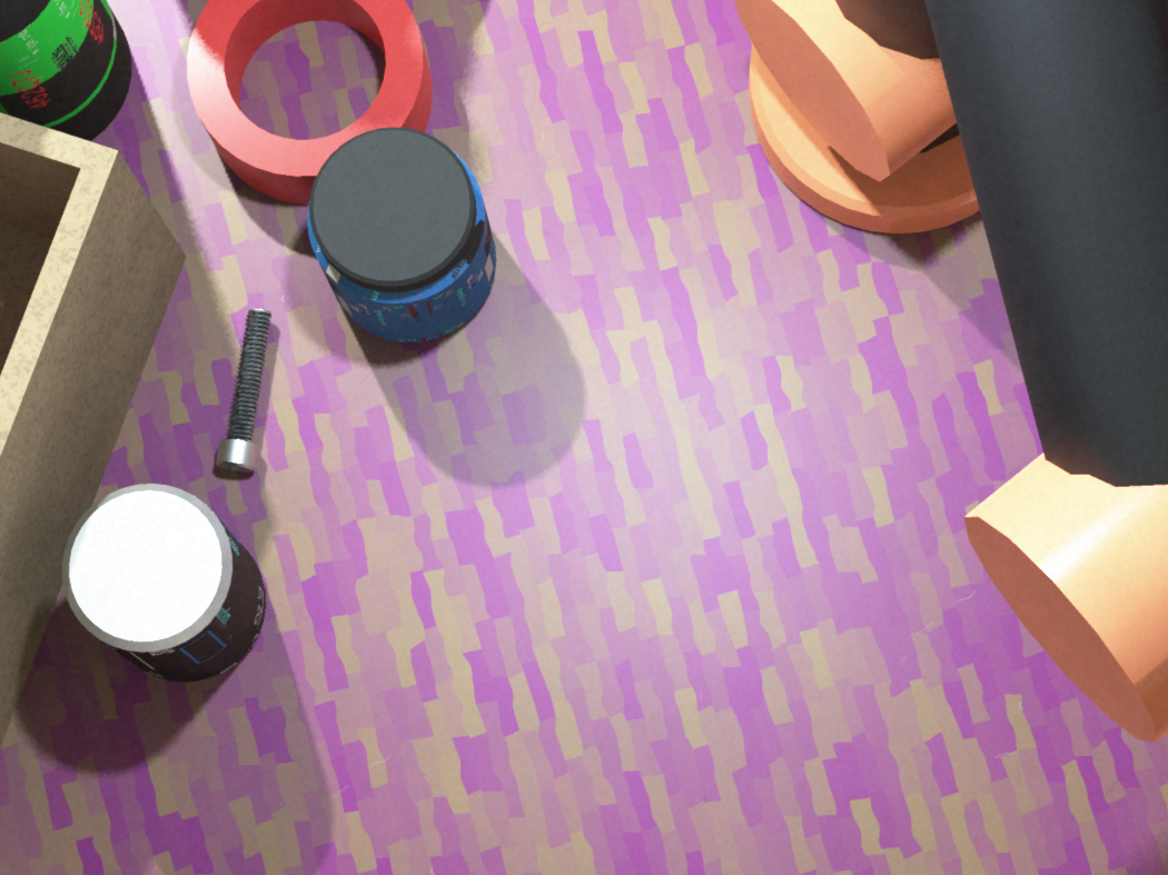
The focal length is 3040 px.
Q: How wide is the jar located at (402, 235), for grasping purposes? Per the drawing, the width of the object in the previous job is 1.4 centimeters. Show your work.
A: Distance ≈ 136.3 cm
Endpoints: (317, 256), (486, 212)
Apparent span = √((486 − 317)² + (256 − 212)²) = 175 px
True span = distance × apparent span ÷ focal length = 136.3 × 175 ÷ 3040 = 7.8 cm
